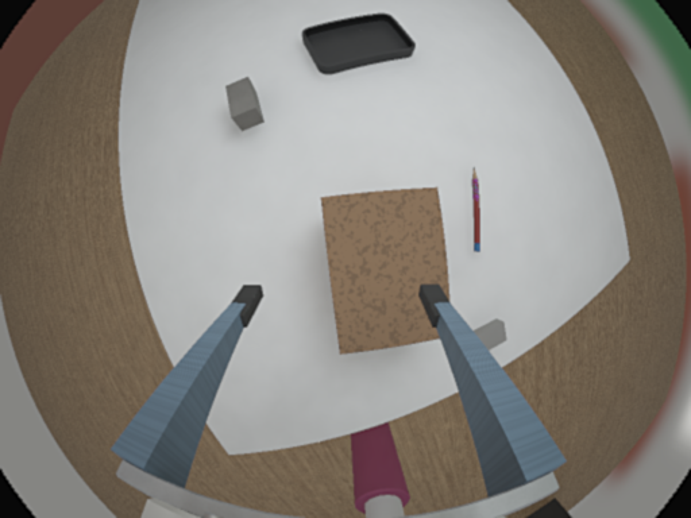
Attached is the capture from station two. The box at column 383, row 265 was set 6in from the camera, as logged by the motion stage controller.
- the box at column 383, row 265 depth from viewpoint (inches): 6
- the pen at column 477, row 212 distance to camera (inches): 8.4
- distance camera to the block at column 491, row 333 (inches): 8.3
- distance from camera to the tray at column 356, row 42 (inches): 8.3
